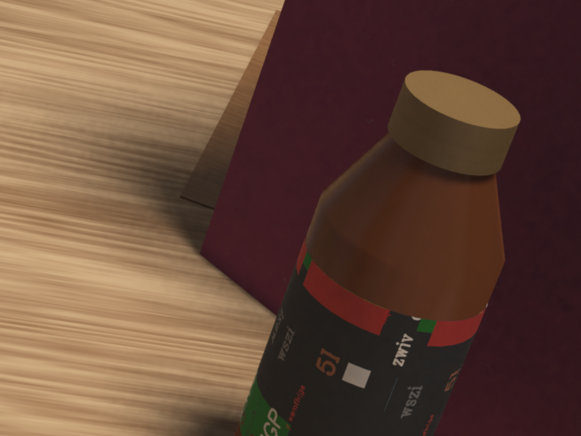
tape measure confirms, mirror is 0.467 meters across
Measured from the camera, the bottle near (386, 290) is 0.484 meters away.
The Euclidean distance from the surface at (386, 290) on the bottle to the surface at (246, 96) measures 0.293 meters.
